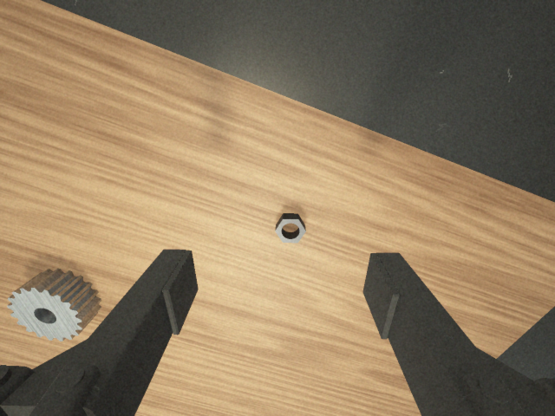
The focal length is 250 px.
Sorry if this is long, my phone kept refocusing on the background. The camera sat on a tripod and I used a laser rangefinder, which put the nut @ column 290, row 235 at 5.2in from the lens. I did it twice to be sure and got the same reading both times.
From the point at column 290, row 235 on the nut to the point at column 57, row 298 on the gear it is 5.3in.
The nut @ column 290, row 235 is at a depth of 5.2in.
